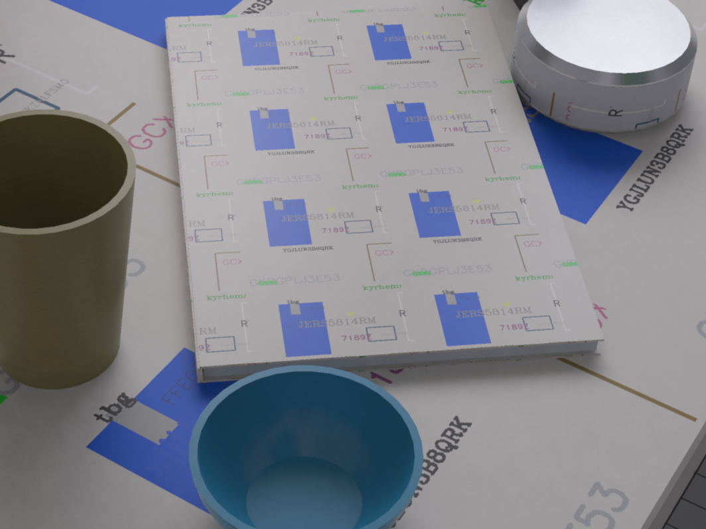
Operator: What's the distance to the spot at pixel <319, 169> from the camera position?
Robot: 69.6 cm
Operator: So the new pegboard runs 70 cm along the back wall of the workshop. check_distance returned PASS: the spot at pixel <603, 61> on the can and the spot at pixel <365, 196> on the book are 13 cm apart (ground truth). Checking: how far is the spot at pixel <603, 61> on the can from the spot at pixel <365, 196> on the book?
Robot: 13 cm
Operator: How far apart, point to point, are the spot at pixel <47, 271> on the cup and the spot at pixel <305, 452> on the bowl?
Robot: 11.5 cm
